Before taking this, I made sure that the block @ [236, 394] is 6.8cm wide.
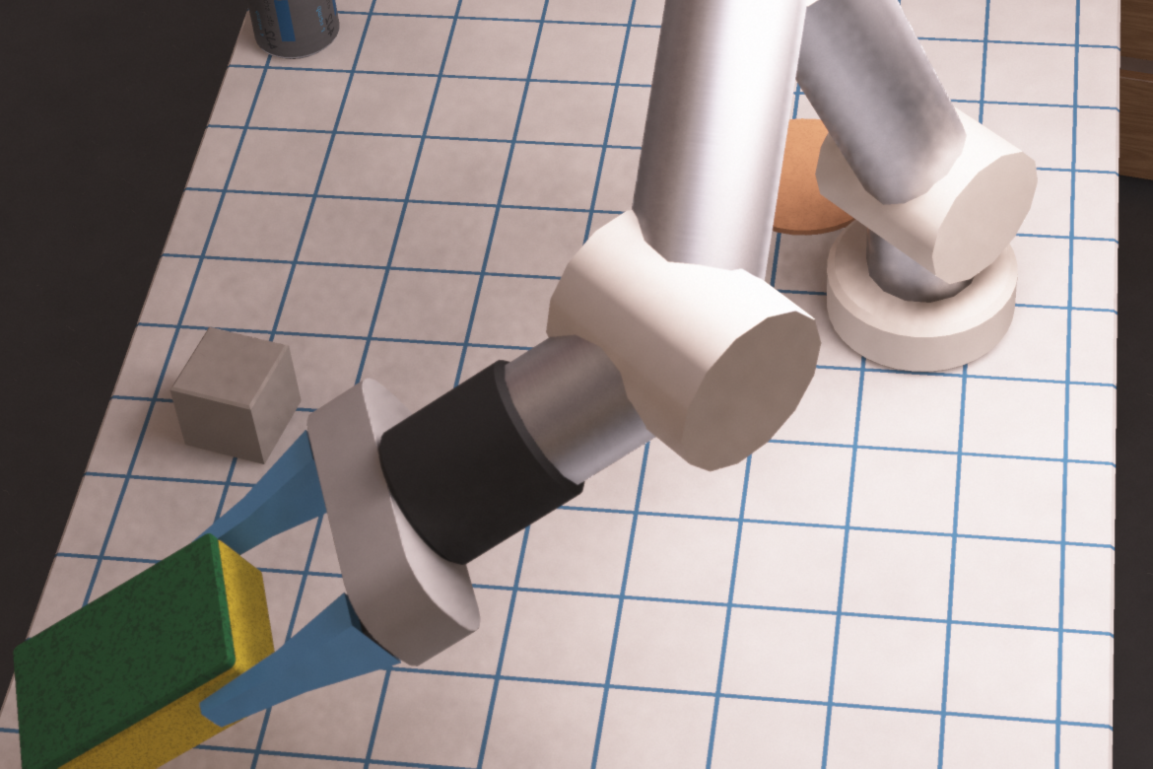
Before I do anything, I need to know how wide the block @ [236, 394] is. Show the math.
Physical size = 6.8 cm (from the question)
Answer: 6.8 cm
